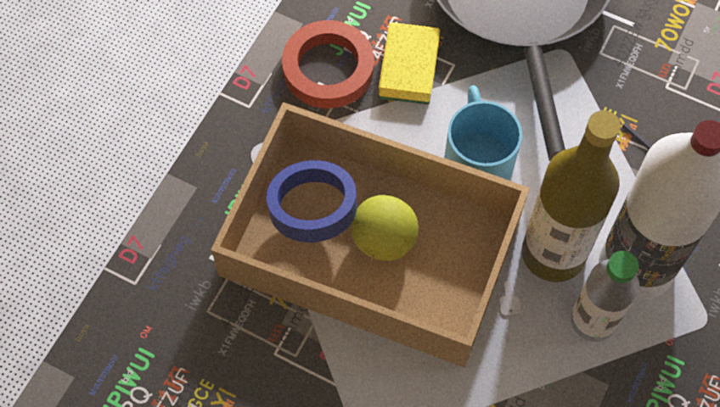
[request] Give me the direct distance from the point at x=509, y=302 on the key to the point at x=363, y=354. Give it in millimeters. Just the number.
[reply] 176
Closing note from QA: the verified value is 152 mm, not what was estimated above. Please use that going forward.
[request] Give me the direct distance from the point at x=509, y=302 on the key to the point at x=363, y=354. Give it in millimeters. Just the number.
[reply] 152
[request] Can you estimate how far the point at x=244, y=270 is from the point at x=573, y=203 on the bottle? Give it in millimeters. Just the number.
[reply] 319
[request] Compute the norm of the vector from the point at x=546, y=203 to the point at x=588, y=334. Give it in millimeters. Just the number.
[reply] 158
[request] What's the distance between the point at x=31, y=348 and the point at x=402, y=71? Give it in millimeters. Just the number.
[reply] 781
